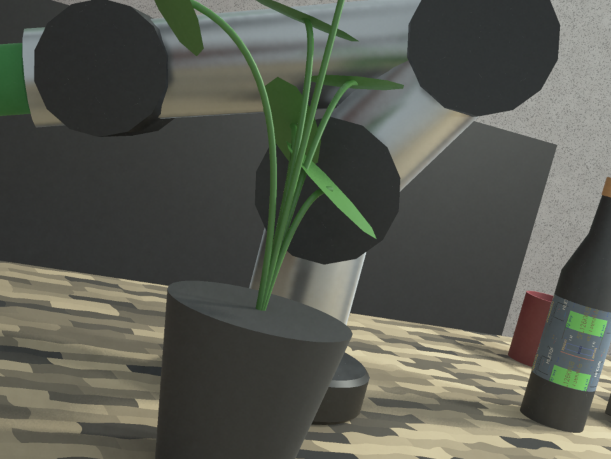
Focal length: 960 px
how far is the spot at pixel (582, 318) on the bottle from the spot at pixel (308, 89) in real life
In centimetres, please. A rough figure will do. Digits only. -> 42
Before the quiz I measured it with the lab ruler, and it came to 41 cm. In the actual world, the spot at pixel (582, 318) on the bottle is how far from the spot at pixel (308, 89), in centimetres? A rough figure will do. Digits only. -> 41
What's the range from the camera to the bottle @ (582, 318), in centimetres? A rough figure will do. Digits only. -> 84
